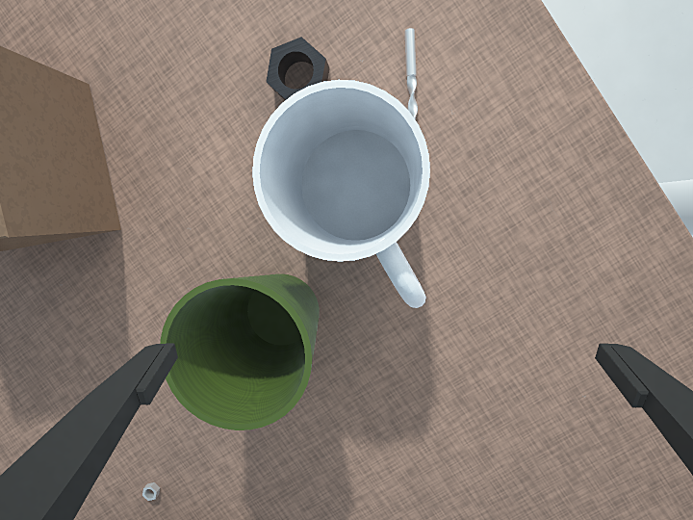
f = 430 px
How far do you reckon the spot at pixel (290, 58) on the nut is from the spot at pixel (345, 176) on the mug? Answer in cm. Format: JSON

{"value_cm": 7.6}

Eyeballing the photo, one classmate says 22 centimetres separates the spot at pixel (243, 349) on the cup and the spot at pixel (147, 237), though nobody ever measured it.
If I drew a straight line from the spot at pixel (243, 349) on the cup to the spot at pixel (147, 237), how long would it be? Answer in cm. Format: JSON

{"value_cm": 10.1}

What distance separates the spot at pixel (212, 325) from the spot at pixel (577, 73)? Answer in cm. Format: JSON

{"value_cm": 25.2}

